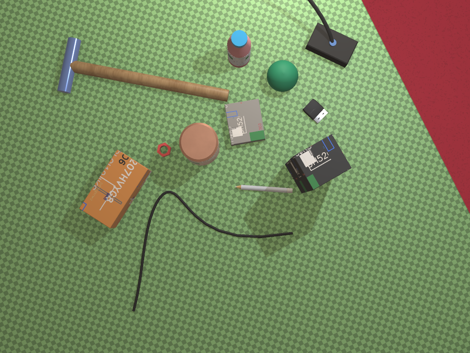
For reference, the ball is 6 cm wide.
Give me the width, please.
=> 6 cm
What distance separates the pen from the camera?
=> 131 cm
